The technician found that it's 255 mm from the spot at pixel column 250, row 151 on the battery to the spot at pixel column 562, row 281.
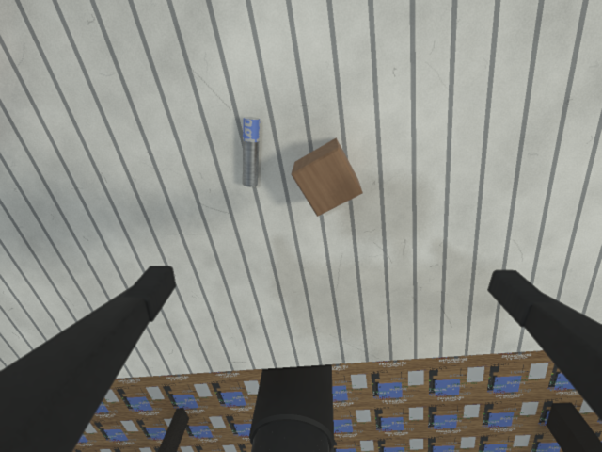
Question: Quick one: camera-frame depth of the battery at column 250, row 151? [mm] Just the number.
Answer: 197

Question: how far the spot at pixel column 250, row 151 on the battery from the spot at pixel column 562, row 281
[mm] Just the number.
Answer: 255

